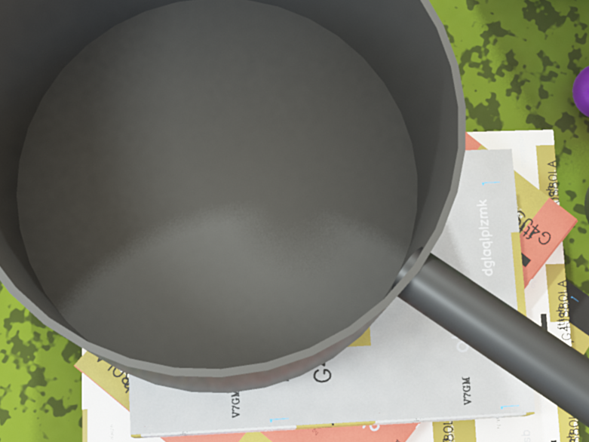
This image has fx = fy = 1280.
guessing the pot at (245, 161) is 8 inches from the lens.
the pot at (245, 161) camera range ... 24 inches
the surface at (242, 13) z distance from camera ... 25 inches
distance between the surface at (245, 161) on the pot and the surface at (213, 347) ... 4 inches
